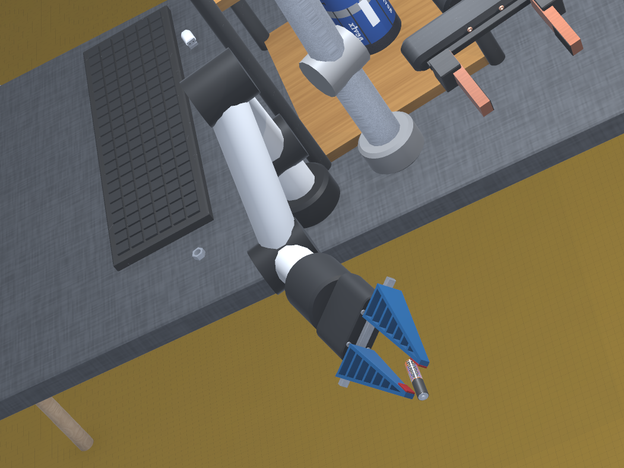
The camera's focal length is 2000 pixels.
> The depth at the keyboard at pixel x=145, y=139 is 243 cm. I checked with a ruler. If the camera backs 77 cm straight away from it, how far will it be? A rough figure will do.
320 cm
